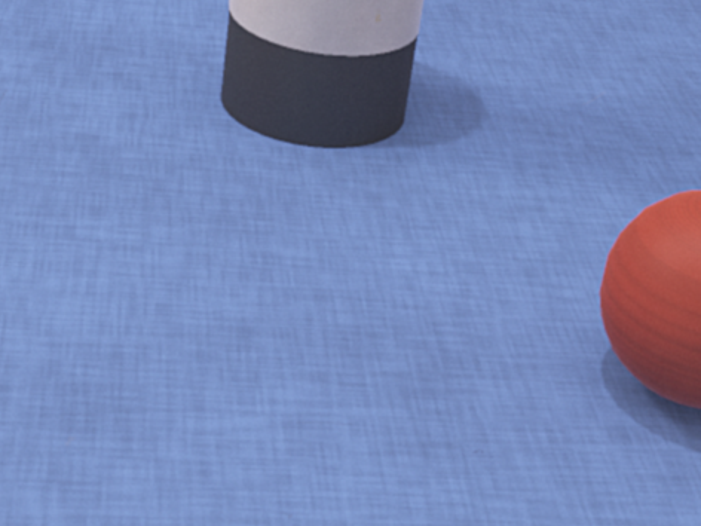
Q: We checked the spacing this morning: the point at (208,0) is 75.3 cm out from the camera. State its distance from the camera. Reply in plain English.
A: Depth: 75.3 cm.
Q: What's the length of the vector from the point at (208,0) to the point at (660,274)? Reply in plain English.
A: Straight line: 33.2 cm.
